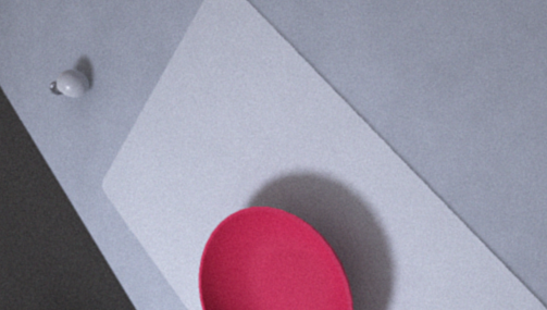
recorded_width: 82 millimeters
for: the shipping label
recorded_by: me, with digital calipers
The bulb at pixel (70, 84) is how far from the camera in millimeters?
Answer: About 485 millimeters.
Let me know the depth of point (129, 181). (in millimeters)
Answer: About 477 millimeters.
